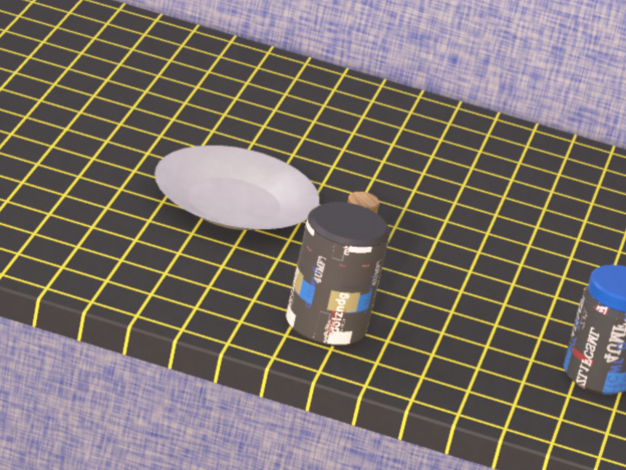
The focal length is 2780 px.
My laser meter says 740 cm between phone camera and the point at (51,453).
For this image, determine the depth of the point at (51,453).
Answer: It's 740 cm.
